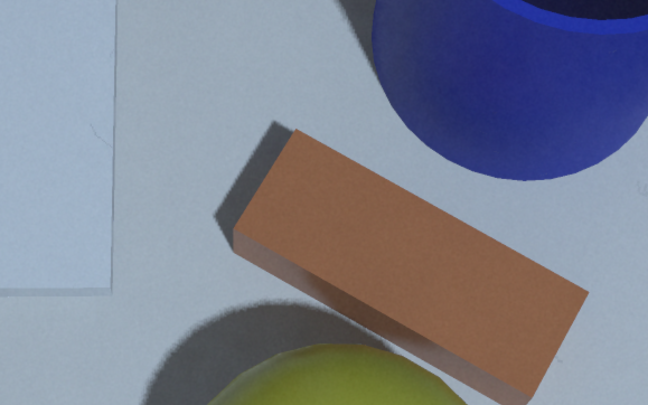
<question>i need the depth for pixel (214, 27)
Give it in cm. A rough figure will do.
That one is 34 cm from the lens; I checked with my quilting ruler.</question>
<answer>34</answer>
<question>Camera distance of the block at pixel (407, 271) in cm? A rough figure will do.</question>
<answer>31</answer>
